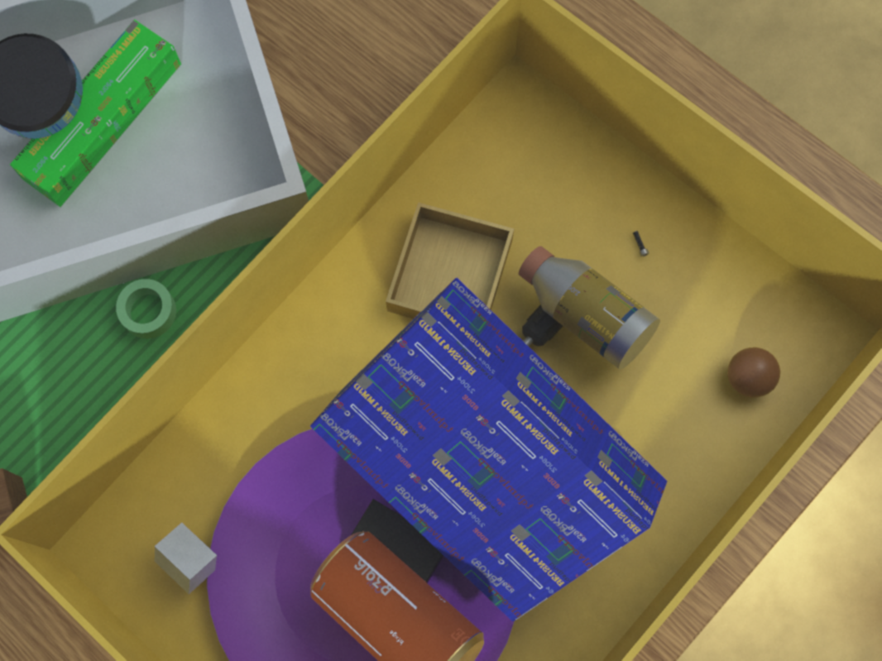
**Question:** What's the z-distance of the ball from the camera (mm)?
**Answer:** ~982 millimetres

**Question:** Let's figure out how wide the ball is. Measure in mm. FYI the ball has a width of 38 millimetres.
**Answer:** 38 millimetres

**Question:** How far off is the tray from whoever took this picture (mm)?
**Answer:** ~1022 millimetres

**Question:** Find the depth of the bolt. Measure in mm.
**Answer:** ~1011 millimetres

